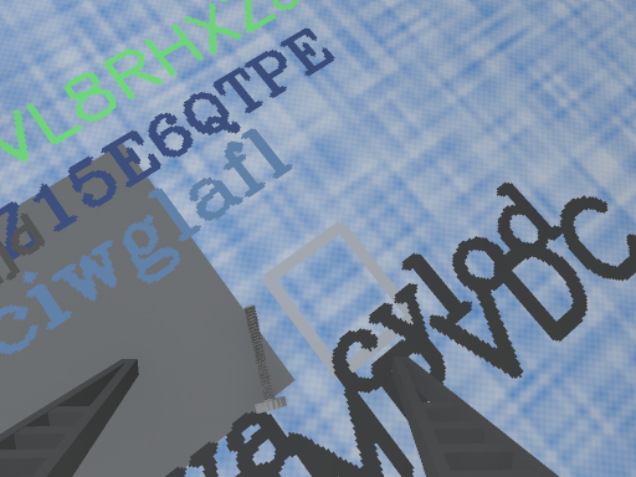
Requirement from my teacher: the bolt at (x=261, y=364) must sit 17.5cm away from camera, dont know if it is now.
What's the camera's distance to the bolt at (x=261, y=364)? 11.3cm
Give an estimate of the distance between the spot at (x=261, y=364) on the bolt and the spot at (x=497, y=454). 5.5cm
